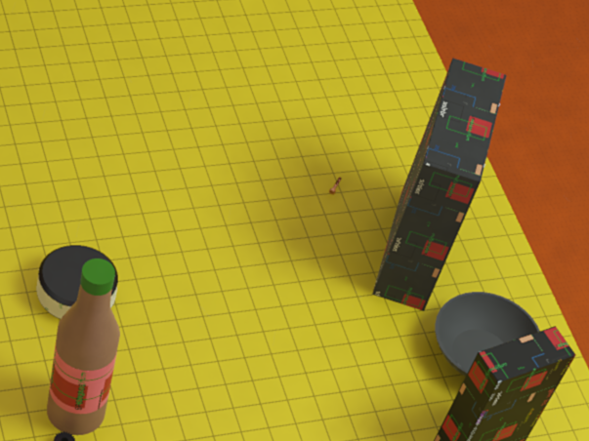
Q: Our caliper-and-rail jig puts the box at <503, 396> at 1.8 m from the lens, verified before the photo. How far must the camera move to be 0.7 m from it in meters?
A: 1.1 m
